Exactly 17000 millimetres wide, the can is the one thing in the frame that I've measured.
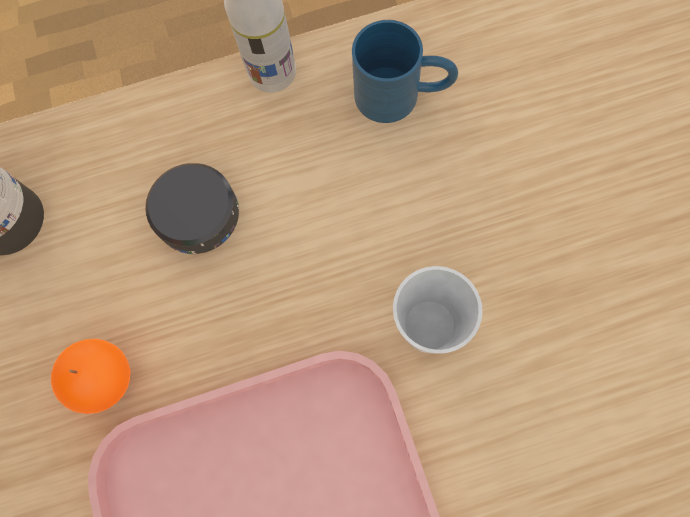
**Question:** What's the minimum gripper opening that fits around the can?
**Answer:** About 88 millimetres, going by the photo. Is 17000 millimetres a typo?

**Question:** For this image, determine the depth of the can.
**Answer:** about 602 millimetres

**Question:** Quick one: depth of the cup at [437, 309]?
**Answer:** about 595 millimetres

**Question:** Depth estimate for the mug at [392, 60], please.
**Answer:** about 657 millimetres

